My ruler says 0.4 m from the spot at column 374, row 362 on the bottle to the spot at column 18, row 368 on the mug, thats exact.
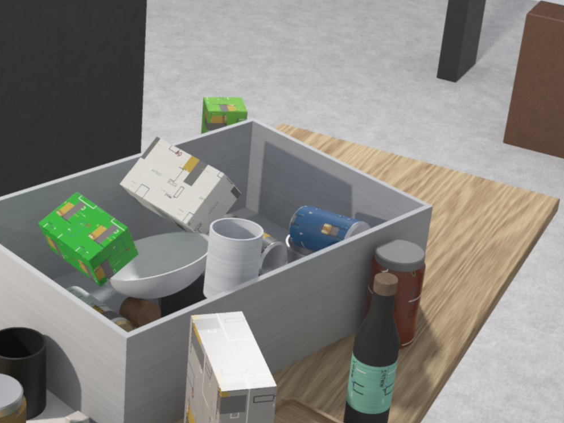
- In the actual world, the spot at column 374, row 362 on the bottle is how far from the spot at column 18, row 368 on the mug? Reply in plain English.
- I'll go with the given 0.4 m.
